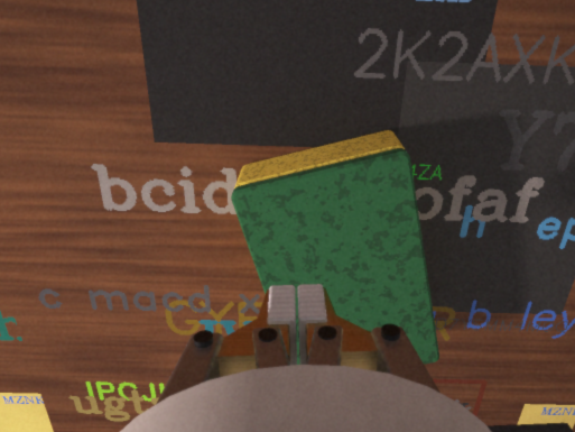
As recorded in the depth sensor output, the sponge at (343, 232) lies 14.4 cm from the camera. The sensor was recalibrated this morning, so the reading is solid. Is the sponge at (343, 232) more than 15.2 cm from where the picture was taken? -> no
